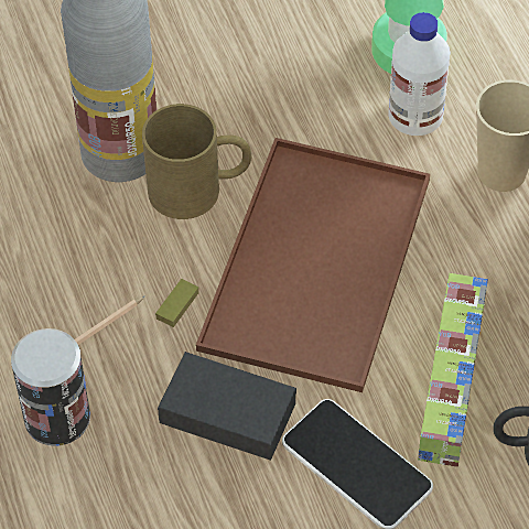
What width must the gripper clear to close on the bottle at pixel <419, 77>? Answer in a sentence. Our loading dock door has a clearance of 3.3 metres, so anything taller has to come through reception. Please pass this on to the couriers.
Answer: The physical width of the bottle at pixel <419, 77> comes out to 0.06 metres.
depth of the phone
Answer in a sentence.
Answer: In camera coordinates, the phone has a depth of 1.88 metres.
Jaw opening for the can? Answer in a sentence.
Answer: The width of the can is 0.06 metres.
